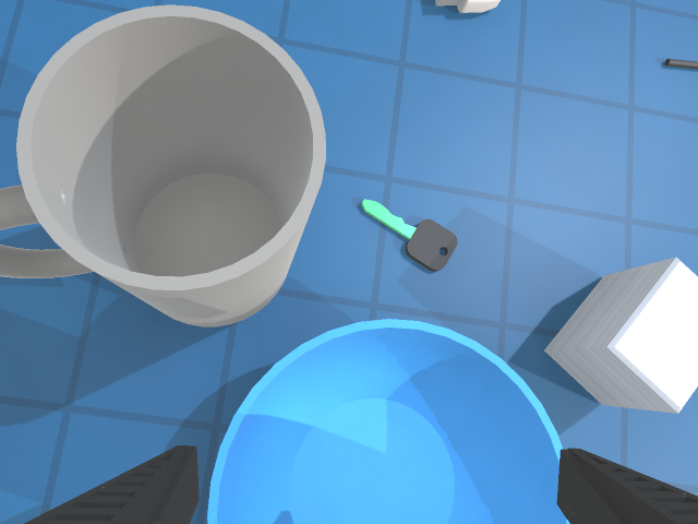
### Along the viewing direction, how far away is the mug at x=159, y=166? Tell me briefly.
Depth: 20.4cm.

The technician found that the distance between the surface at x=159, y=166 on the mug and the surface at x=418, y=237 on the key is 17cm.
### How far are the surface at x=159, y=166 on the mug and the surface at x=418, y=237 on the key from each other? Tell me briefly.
According to the information above, 17cm.

